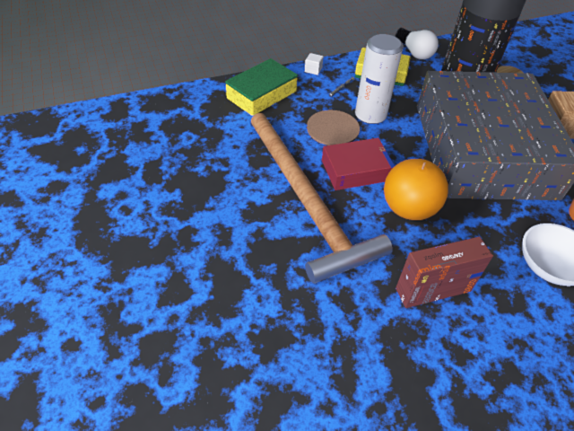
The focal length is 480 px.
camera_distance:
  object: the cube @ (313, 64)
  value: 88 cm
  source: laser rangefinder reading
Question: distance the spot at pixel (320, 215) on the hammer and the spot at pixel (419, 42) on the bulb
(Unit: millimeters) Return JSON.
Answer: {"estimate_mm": 465}

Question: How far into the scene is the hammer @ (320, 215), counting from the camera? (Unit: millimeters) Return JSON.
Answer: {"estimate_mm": 641}

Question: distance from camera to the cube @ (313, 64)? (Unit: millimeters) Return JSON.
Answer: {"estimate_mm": 880}

